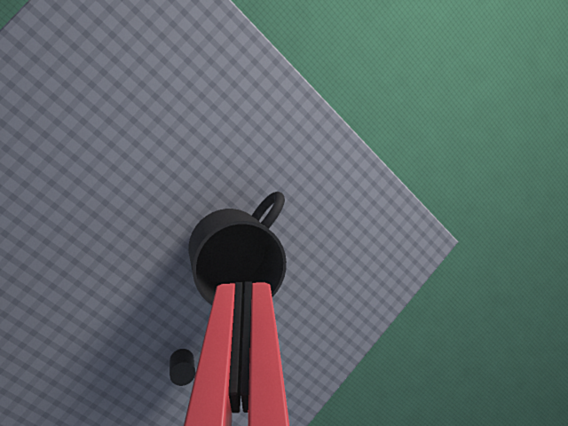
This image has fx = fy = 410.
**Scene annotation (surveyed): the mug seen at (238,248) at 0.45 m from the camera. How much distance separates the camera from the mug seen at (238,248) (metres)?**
Based on your figure, 0.45 m.

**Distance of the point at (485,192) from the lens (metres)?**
The camera is 1.32 m from the point at (485,192).

